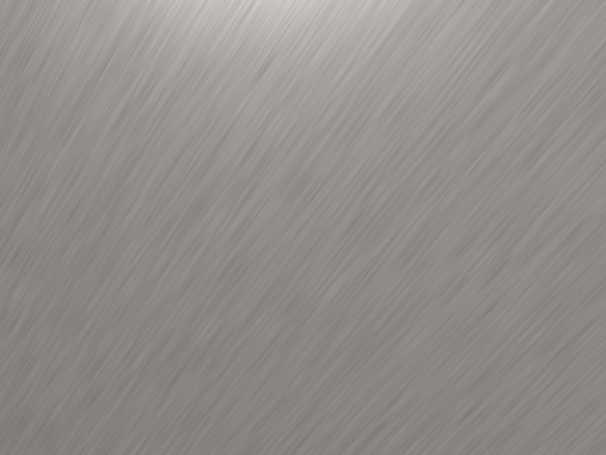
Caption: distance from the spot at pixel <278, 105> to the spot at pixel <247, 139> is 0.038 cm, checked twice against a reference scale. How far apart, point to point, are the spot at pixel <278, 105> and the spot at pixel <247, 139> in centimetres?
0.038 cm can't be right. It looks like about 1.2 cm.
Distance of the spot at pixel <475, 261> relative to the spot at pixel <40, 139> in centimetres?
They're about 11 cm apart.
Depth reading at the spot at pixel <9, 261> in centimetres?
About 25.4 cm.
